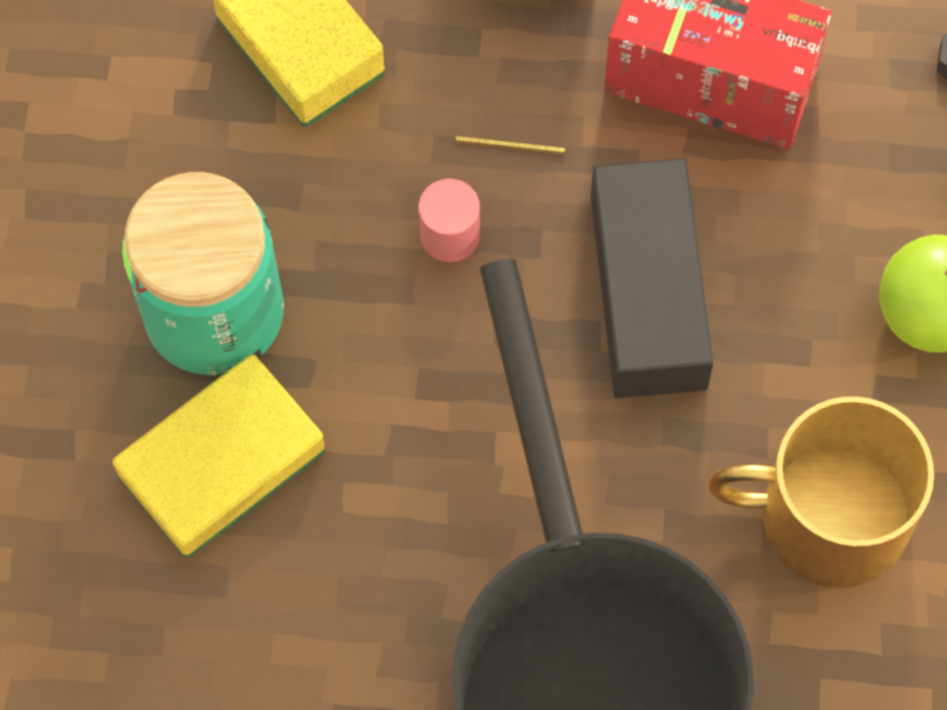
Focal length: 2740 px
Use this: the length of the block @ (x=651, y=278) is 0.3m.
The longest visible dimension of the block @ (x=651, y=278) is 0.3m.
